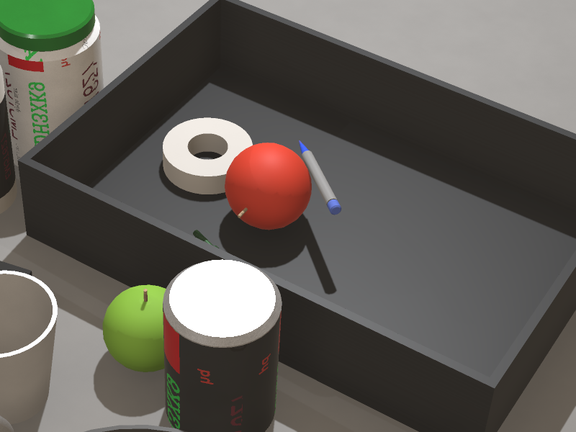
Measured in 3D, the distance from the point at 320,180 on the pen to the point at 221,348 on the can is 22 cm.
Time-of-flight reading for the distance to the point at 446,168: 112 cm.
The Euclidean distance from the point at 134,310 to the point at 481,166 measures 33 cm.
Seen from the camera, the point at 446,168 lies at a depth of 112 cm.
